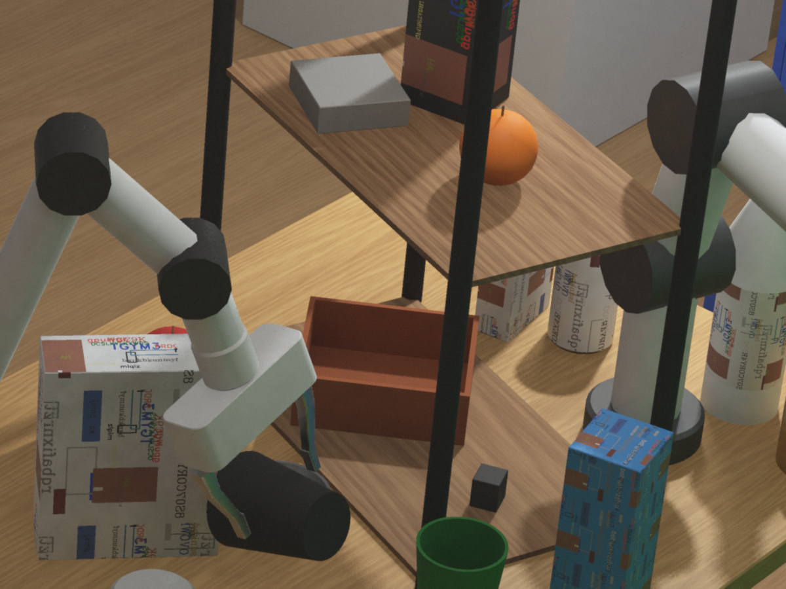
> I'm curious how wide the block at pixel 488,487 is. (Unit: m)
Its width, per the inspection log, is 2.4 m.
About 0.03 m, going by the photo. Is 2.4 m a typo?
